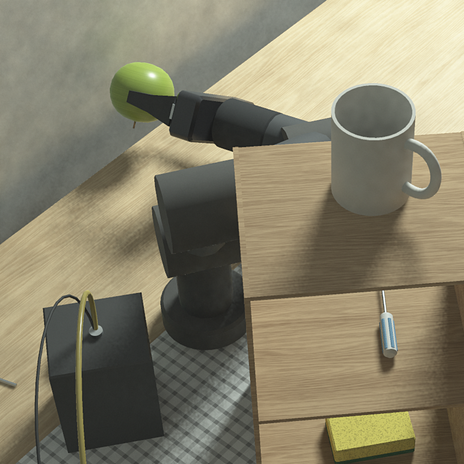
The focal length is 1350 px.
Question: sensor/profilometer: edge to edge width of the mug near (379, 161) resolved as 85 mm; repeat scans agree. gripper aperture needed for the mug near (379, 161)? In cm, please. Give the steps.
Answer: Real span = 8.5 cm (your figure)
So the width is 8.5 cm.
